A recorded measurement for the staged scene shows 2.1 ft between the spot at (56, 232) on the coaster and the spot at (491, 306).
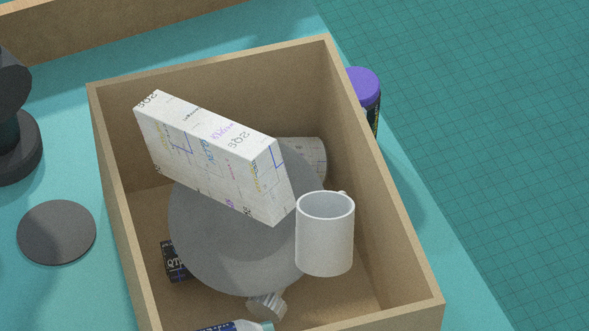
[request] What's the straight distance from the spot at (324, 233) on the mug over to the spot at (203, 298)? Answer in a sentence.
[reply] It comes to 0.8 ft.
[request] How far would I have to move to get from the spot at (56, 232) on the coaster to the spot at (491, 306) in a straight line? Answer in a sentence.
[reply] It comes to 2.1 ft.
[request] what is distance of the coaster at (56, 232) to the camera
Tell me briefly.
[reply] 6.4 ft from the camera.
